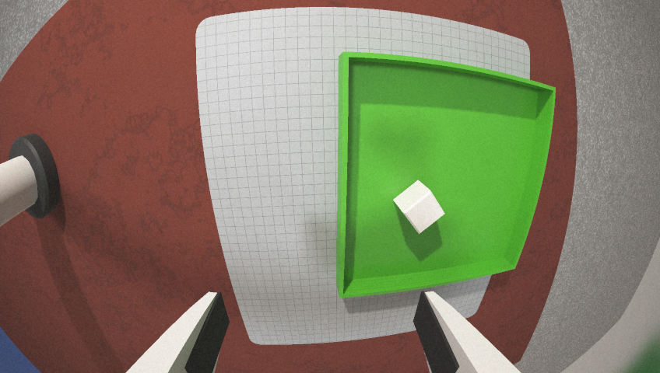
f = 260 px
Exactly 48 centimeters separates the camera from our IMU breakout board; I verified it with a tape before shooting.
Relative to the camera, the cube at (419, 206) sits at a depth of 18 centimeters.
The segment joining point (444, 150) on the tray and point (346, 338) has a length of 22 centimeters.
